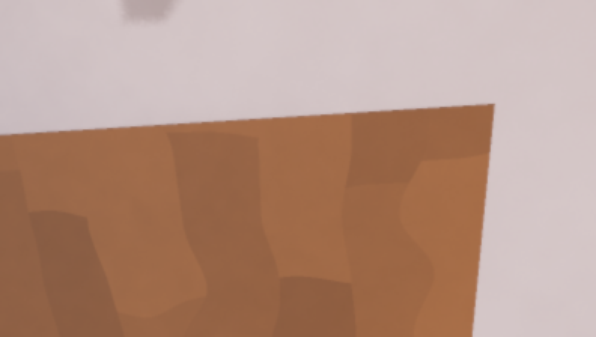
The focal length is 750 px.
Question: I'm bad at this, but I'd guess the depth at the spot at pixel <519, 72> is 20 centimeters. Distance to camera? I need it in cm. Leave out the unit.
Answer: 16.3

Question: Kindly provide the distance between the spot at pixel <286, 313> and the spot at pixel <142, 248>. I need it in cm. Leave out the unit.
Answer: 4.1

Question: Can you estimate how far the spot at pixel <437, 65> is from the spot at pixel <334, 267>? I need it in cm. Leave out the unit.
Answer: 5.6

